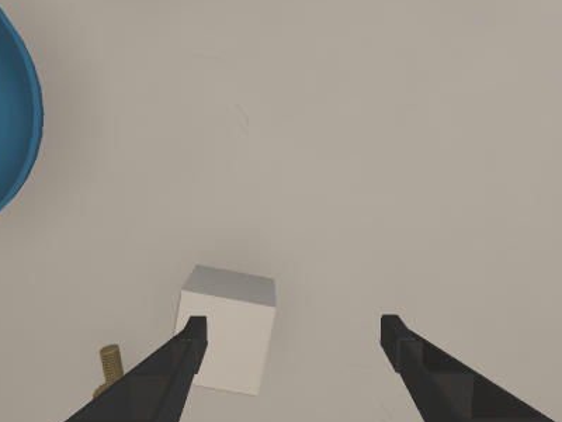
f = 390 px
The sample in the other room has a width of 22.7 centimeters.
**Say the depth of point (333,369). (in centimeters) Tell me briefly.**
Roughly 26.8 centimeters from the viewpoint.

